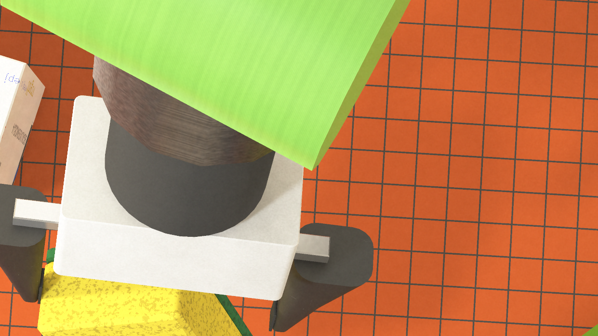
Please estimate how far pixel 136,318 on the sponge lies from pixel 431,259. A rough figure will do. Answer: About 24cm, straight-line.
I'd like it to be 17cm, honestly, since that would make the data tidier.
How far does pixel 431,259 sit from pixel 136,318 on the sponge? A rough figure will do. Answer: Around 24cm, point to point.
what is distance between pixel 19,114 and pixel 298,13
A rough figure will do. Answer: About 41cm, straight-line.
